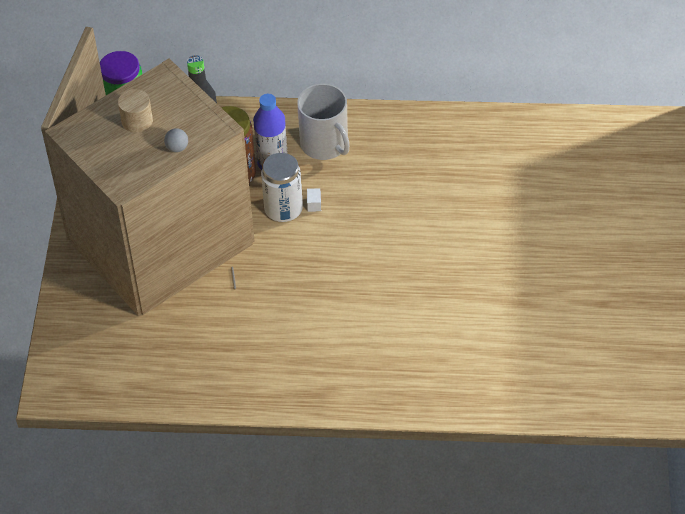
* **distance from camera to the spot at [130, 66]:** 3.36 meters
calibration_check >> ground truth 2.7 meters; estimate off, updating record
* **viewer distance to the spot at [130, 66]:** 2.7 meters
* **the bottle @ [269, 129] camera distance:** 2.64 meters
